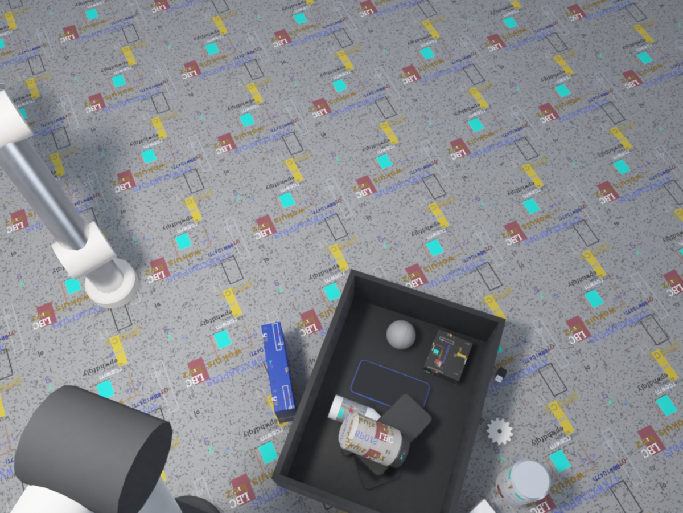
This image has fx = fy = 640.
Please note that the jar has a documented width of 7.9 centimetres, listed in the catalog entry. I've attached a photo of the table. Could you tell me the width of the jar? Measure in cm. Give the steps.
Real size ≈ 7.9 cm (as stated)
There's nothing to calculate: the width is 7.9 cm.
